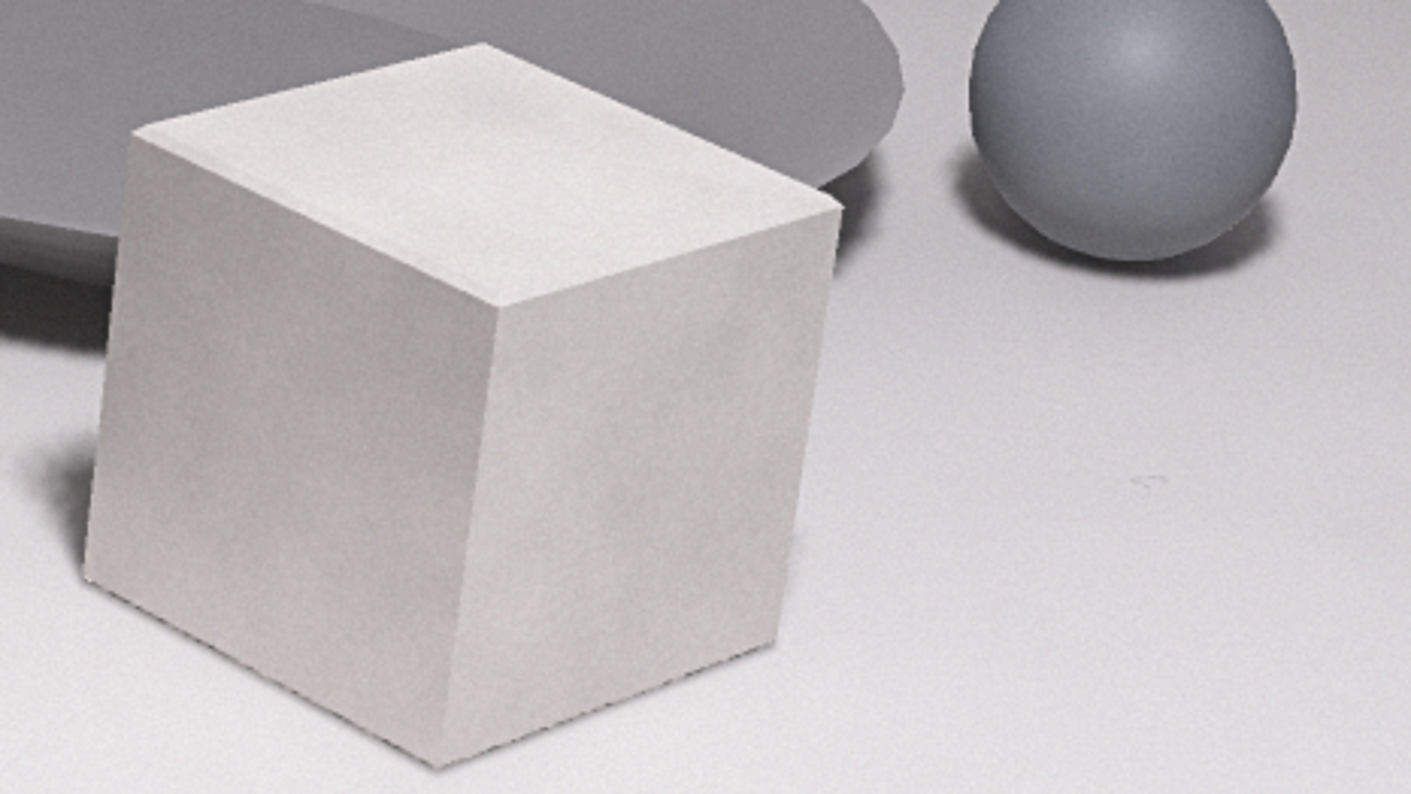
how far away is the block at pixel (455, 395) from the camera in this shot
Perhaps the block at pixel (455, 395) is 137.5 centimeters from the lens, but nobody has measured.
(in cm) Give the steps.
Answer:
True size ≈ 7.9 cm
Opposite edges: (107, 352), (804, 458)
Size in pixels = √((804 - 107)² + (458 - 352)²) = 705 px
Focal length ≈ 5830 px
Distance = focal length · true size / size in pixels = 5830 · 7.9 / 705 = 65.3 cm
